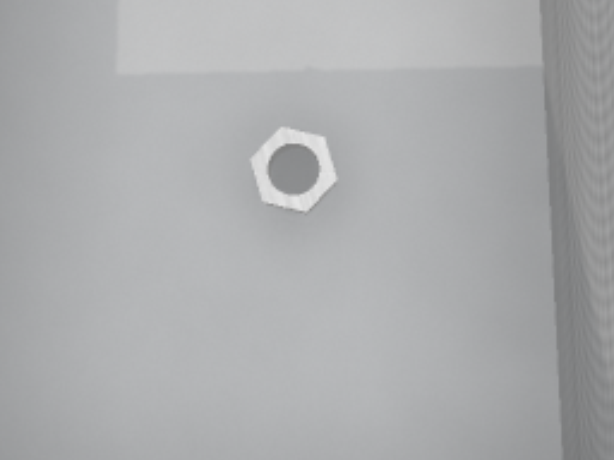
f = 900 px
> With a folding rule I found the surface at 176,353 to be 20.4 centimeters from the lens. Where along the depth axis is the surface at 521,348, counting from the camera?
20.2 centimeters
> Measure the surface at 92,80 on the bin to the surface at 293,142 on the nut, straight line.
5.2 centimeters
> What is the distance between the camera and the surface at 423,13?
20.5 centimeters
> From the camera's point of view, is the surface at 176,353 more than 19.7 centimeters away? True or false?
true
